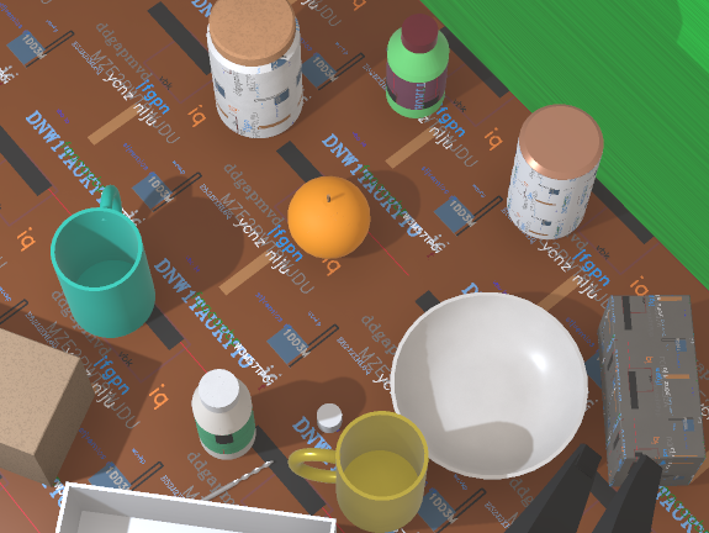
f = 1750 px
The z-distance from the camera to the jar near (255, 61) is 1.37 metres.
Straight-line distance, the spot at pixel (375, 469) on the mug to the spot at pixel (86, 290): 0.26 metres.
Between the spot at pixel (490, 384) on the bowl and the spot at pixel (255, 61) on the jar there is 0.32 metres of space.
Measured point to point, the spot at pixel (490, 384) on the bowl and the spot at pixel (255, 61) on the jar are 0.32 metres apart.
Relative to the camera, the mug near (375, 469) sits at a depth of 1.39 metres.
